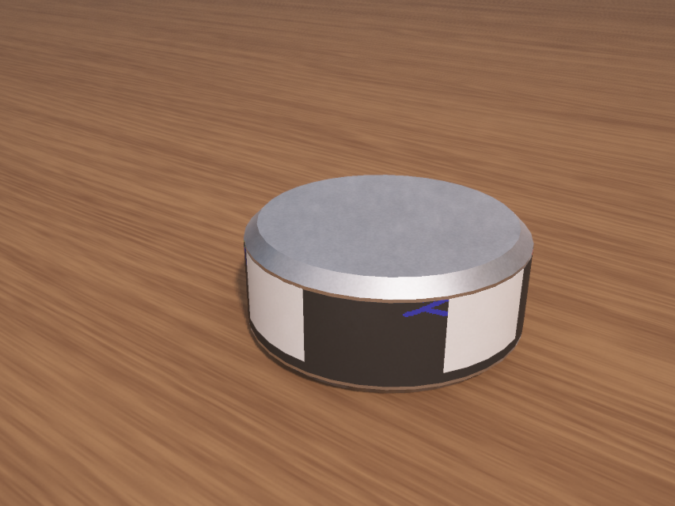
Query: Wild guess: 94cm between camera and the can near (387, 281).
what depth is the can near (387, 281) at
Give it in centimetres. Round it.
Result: 18cm
